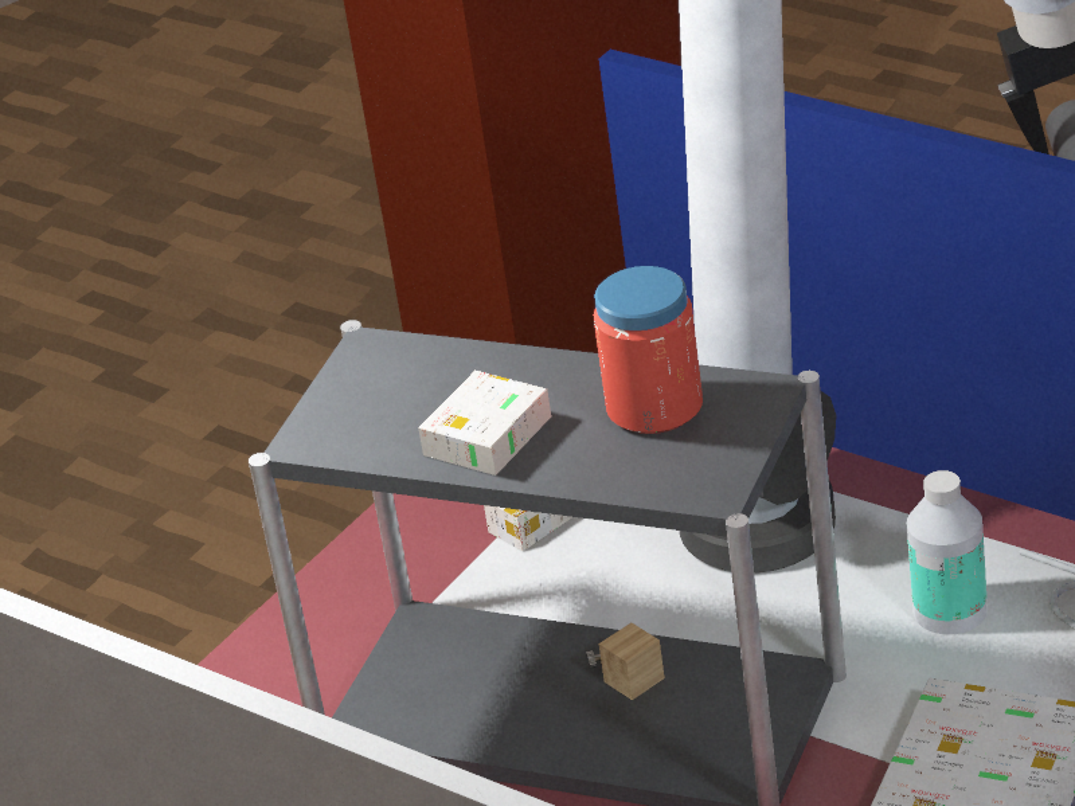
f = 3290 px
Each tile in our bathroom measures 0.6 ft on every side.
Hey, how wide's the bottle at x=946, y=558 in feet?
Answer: 0.2 ft.
